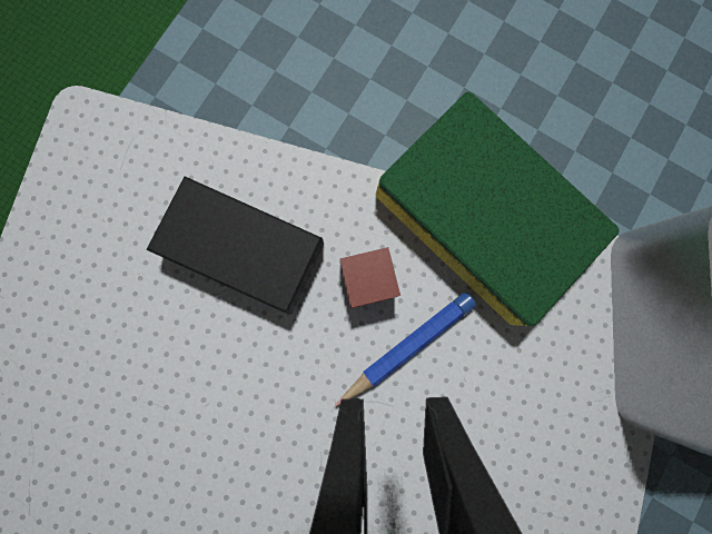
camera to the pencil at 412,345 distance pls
223 millimeters
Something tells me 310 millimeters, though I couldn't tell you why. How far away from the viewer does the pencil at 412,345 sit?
223 millimeters
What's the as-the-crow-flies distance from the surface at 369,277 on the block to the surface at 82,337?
157 millimeters
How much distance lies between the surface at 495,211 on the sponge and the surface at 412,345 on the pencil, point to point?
80 millimeters
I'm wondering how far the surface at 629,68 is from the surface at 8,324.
381 millimeters
